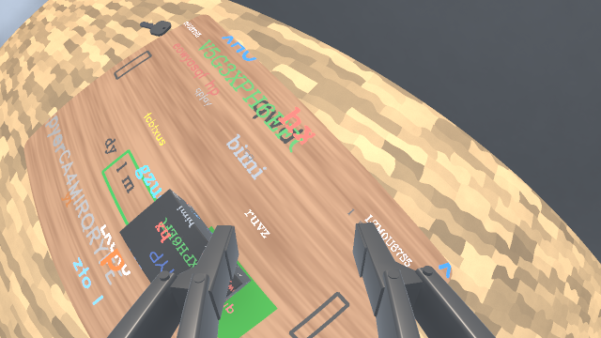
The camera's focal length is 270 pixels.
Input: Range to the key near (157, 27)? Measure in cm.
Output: Maybe 25.8 centimeters.
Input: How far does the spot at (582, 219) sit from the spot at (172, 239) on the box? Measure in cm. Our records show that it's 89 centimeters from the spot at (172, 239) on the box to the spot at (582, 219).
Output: I'll go with the given 89 centimeters.
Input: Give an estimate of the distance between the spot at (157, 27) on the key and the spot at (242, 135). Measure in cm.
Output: Straight line: 18.6 centimeters.
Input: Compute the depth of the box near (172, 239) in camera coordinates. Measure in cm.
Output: The camera is 13.6 centimeters from the box near (172, 239).
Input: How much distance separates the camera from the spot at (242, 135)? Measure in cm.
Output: 21.5 centimeters from the camera.
